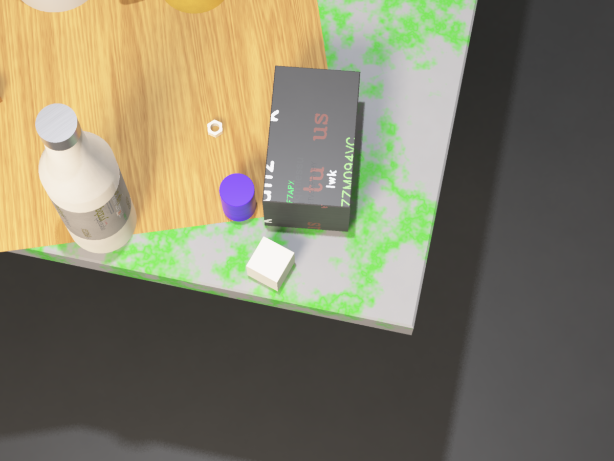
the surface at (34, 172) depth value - 48.3 in
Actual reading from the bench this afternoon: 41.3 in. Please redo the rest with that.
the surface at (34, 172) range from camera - 41.3 in
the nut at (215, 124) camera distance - 41.6 in
